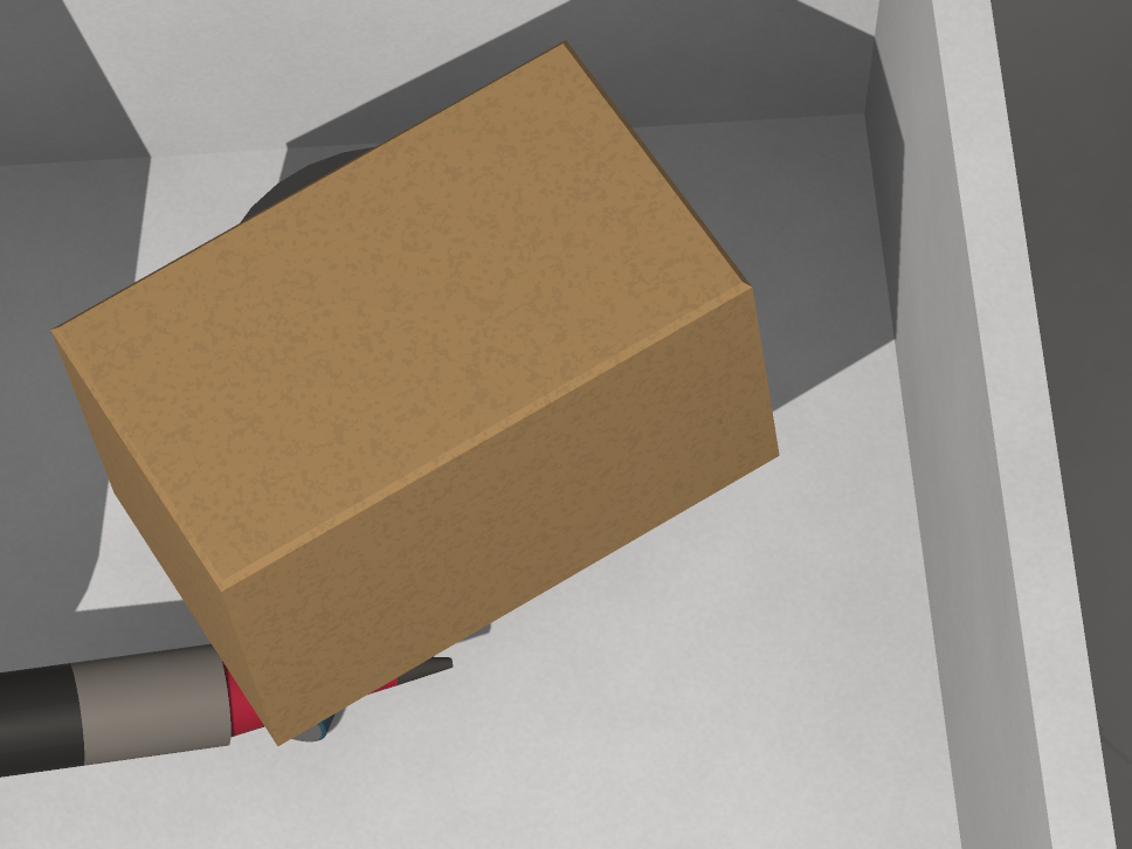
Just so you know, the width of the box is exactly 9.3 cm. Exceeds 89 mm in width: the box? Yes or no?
Yes

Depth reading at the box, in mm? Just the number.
694

